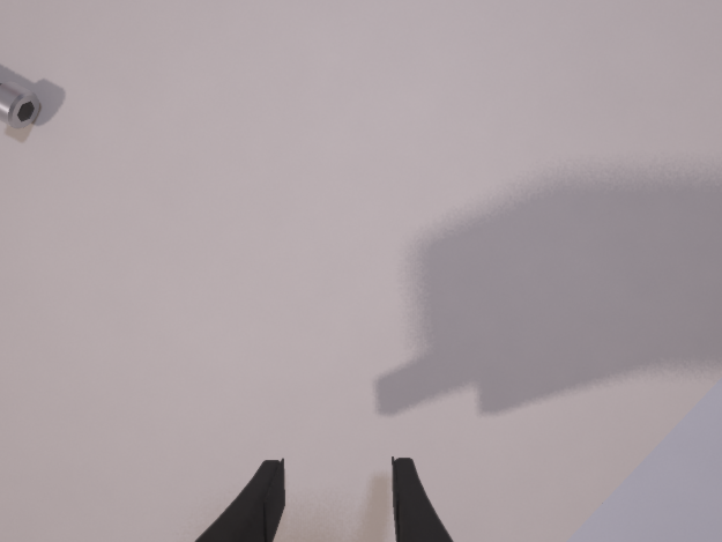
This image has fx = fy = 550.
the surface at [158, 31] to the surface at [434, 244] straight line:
10.8 cm
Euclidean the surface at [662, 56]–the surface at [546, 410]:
11.5 cm
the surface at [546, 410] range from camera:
17.9 cm
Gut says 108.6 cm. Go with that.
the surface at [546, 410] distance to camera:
17.9 cm
